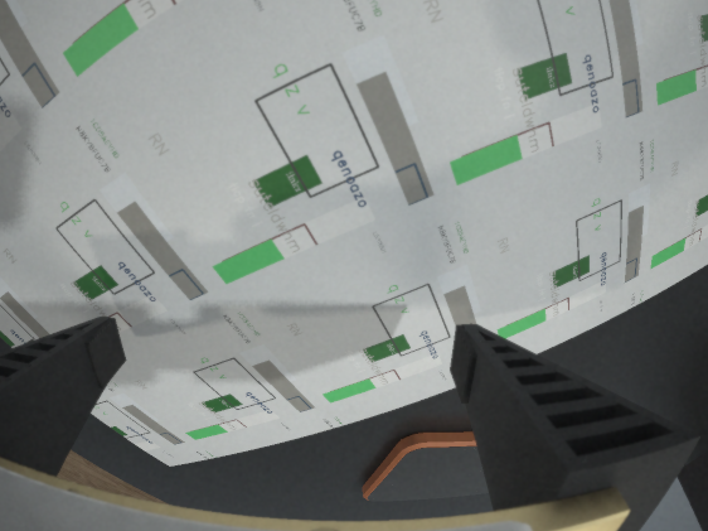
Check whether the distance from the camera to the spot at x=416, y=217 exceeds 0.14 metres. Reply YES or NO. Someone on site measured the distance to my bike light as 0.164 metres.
NO
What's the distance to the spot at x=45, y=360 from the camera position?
0.072 metres
